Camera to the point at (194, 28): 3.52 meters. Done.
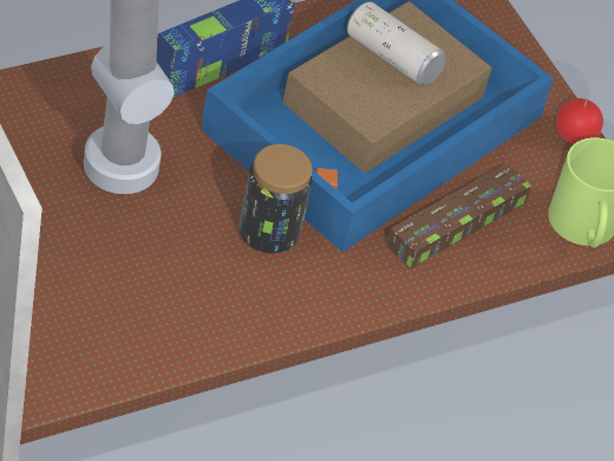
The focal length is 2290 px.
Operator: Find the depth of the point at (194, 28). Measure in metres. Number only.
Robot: 3.52
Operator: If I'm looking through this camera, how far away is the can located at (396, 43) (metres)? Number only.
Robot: 3.54
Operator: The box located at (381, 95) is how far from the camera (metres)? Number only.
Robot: 3.53
